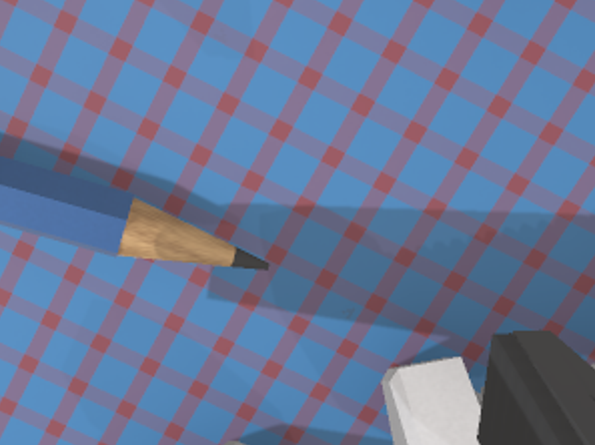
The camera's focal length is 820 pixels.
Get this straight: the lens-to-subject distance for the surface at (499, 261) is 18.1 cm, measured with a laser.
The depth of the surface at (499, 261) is 18.1 cm.
